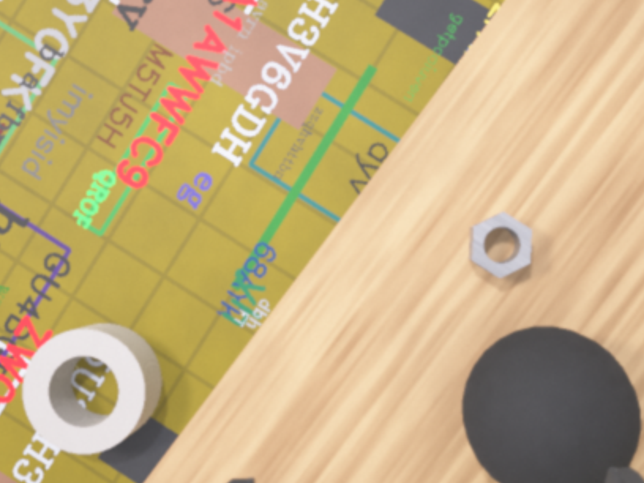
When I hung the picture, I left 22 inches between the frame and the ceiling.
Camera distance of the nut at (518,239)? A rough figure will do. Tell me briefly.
Roughly 10 inches from the viewpoint.
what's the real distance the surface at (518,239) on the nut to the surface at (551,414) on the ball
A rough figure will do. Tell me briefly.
About 3 inches, straight-line.
